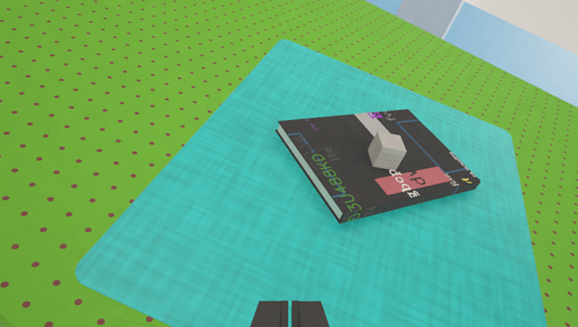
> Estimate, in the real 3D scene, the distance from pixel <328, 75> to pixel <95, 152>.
Approximately 11.6 inches.
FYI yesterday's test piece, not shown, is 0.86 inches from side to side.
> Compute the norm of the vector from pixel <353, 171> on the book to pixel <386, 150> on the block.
That's roughly 1.4 inches.
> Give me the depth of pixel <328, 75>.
20.8 inches, roughly.
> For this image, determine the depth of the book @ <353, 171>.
About 15.1 inches.
